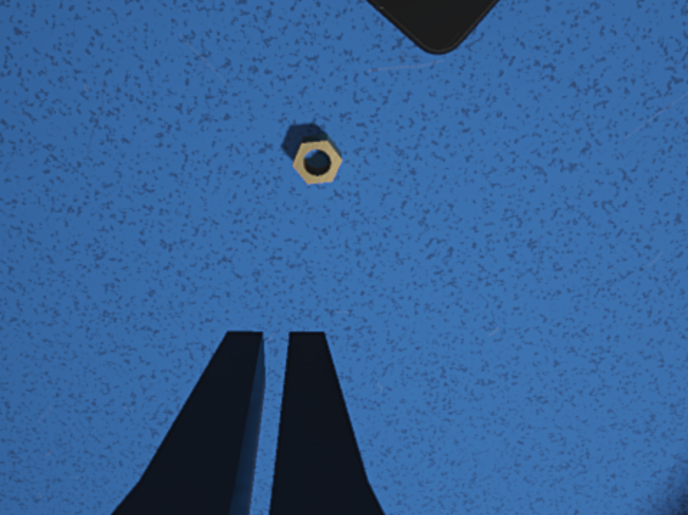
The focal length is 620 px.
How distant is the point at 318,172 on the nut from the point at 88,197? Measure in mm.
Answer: approximately 92 mm
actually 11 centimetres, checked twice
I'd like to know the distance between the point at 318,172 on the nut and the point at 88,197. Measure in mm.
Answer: 110 mm
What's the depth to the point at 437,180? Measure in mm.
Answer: approximately 286 mm
